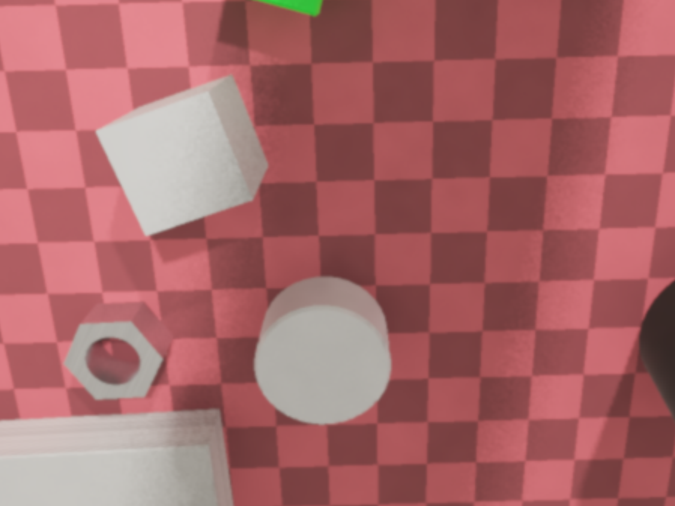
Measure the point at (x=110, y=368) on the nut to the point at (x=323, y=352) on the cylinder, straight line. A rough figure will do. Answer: 3 inches
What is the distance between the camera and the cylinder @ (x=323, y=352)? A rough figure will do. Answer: 9 inches
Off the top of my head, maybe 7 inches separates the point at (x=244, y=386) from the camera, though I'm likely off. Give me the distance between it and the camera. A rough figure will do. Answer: 11 inches
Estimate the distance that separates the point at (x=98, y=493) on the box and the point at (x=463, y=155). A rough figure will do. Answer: 8 inches
